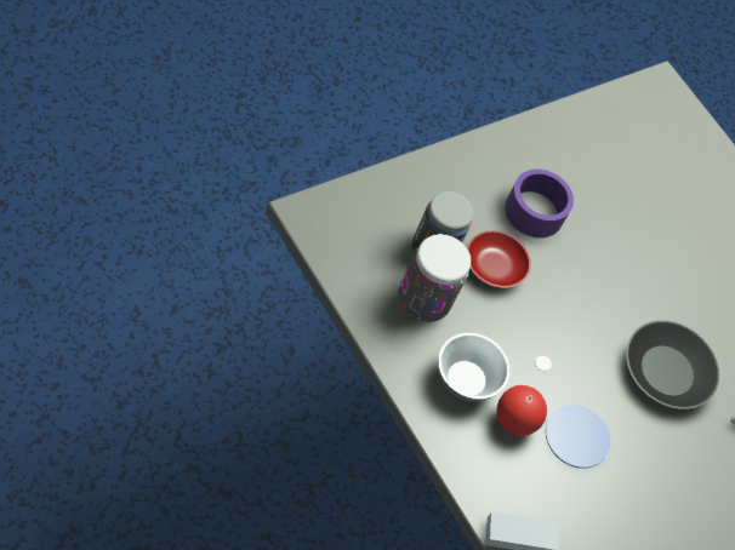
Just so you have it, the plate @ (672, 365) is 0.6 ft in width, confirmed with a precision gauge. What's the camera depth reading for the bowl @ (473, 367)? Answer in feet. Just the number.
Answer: 8.3
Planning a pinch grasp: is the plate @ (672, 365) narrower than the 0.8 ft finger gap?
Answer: Yes.
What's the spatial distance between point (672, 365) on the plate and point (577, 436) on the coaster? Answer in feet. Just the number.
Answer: 0.9
